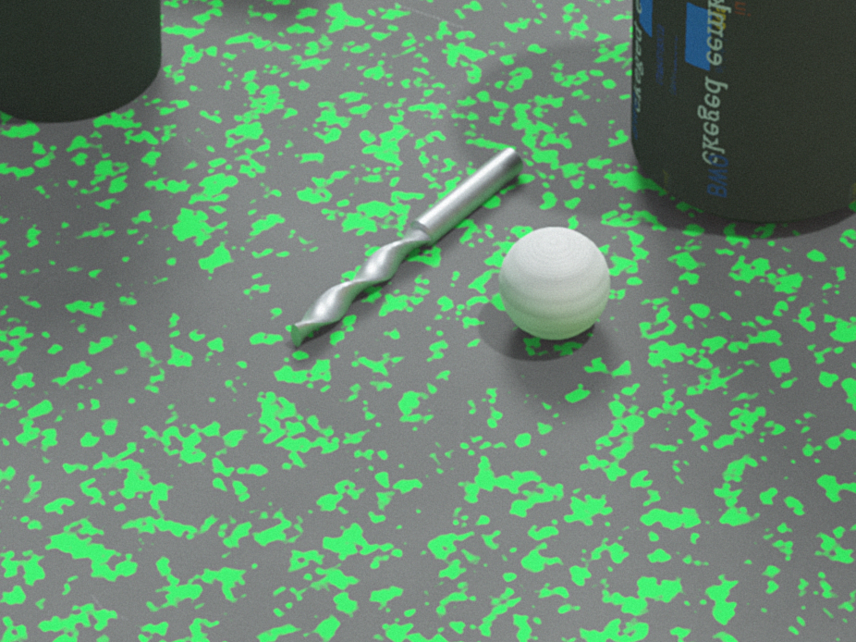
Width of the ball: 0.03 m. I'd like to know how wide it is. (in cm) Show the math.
Actual size = 3.0 cm (your figure)
There's nothing to calculate: the width is 3.0 cm.
